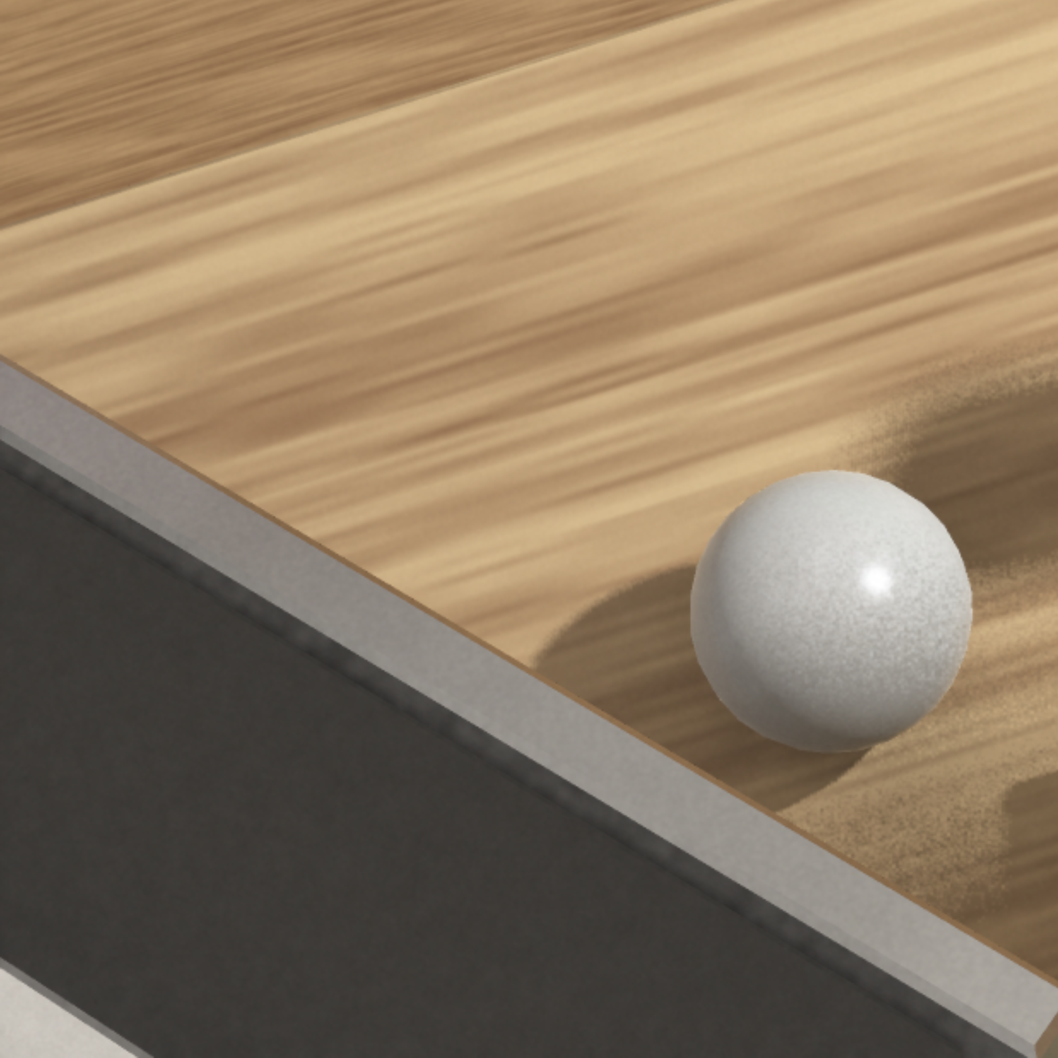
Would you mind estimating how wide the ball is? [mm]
42 mm.

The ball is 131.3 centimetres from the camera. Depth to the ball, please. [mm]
1313 mm.

